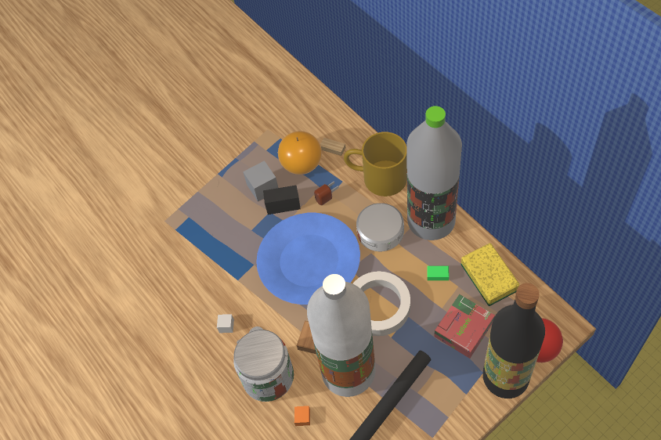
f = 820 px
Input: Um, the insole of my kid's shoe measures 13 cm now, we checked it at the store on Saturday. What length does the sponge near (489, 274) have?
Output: 10 cm
